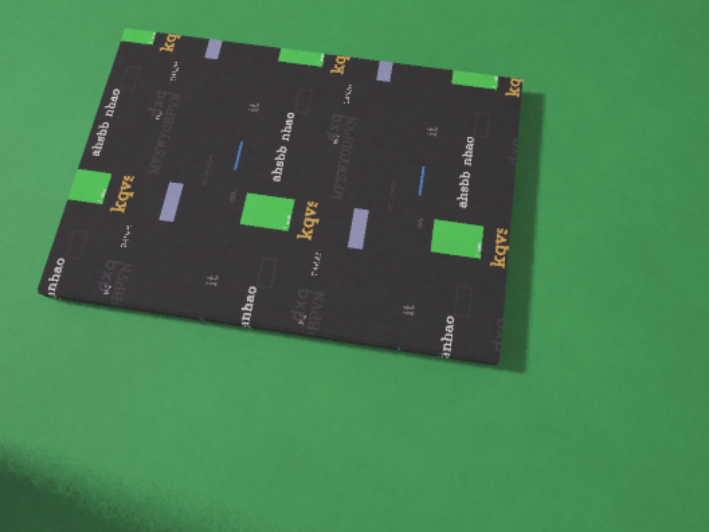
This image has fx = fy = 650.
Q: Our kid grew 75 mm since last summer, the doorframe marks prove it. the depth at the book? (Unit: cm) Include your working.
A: True size ≈ 19.7 cm
Endpoints: (82, 157), (511, 222)
Apparent size = √((511 − 82)² + (222 − 157)²) = 434 px
Depth = focal length × true size ÷ apparent size = 650 × 19.7 ÷ 434 = 29.5 cm
